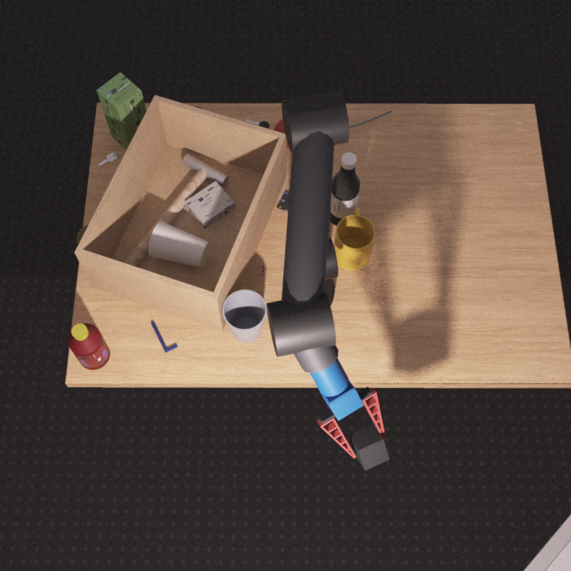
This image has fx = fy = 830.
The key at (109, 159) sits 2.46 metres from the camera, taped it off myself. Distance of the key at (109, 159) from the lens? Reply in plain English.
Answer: The stated value is 2.46 metres.
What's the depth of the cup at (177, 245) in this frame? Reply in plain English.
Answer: 2.24 metres from the camera.
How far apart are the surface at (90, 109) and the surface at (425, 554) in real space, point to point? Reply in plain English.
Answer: It comes to 2.33 metres.
